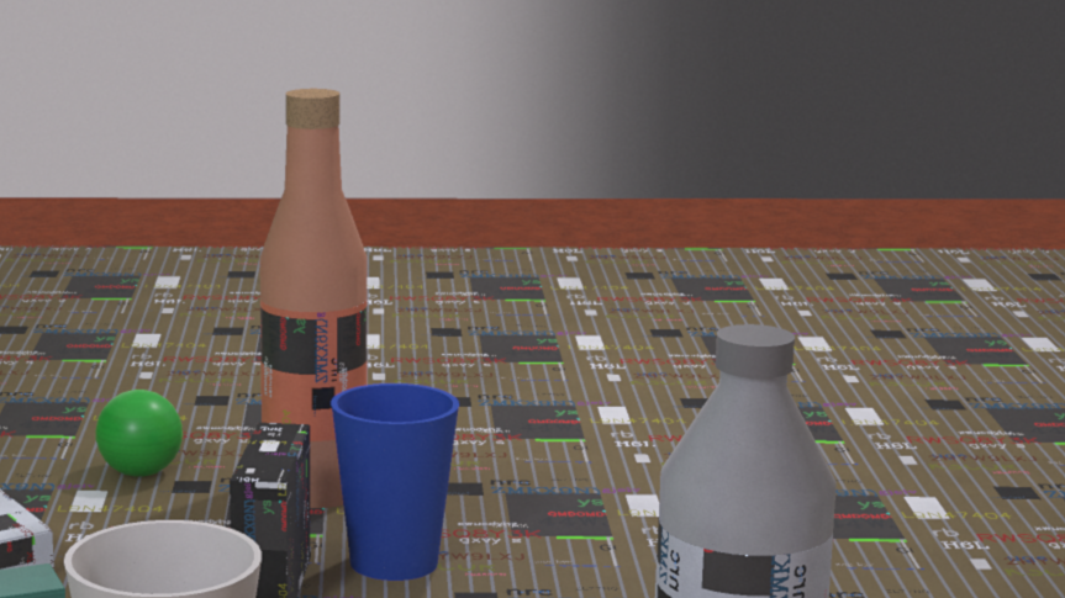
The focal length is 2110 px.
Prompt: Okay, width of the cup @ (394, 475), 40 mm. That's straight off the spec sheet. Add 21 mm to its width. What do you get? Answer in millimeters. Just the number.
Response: 61

